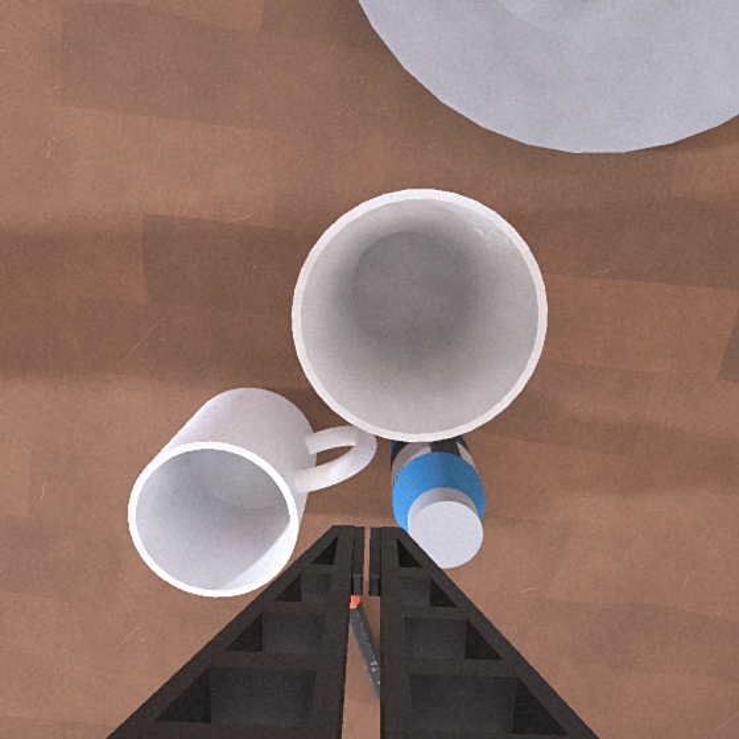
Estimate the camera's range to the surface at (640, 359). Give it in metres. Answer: 0.331
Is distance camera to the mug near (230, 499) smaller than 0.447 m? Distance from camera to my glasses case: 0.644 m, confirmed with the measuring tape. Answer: Yes
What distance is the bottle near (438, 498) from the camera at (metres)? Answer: 0.253
